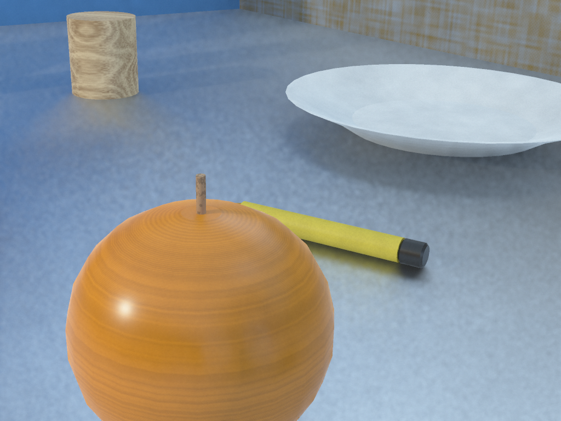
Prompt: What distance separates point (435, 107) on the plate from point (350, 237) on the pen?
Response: Around 25.7 cm

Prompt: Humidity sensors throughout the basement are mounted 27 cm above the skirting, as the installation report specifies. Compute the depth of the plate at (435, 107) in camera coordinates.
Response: Around 55.5 cm

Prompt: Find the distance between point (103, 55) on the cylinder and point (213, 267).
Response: Around 41.2 cm

